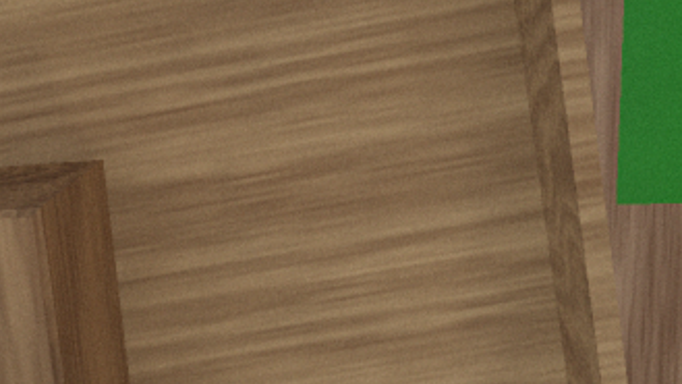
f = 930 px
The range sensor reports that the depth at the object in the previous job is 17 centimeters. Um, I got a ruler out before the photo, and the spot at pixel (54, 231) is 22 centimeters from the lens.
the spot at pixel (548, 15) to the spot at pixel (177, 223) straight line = 12 centimeters
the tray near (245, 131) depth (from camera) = 28 centimeters
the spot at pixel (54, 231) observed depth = 22 centimeters
